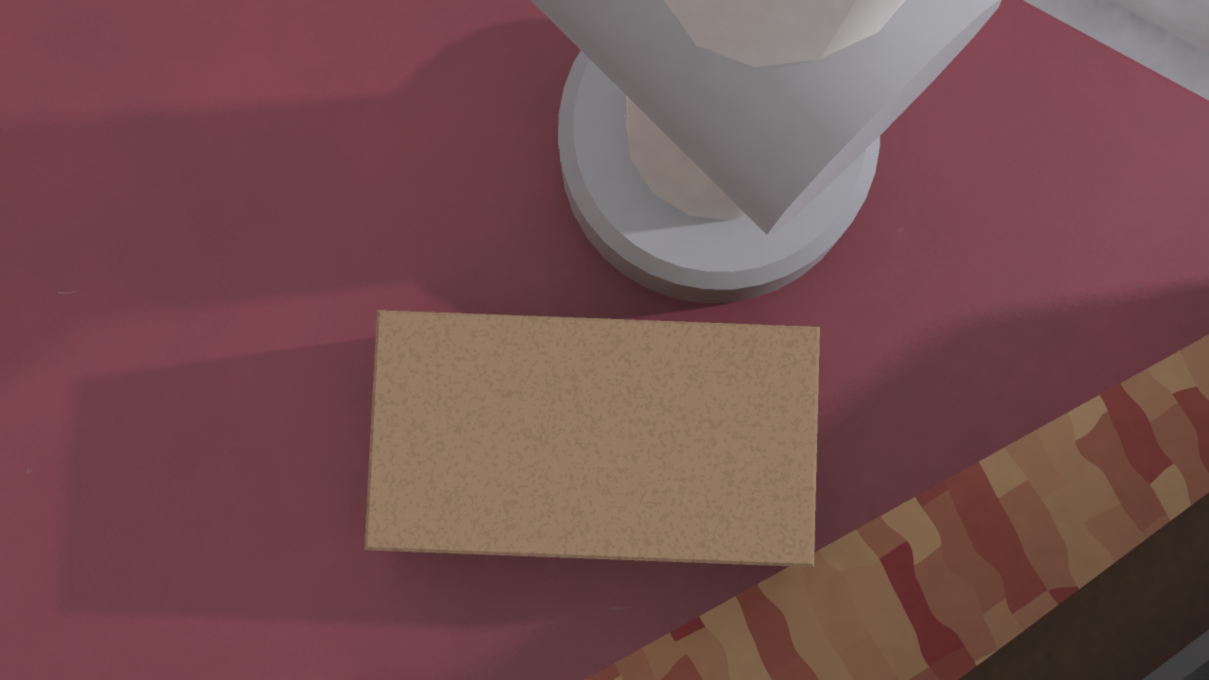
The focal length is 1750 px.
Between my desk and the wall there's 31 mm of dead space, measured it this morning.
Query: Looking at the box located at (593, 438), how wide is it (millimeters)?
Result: 59 mm.
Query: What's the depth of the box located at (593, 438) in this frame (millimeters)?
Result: 430 mm.
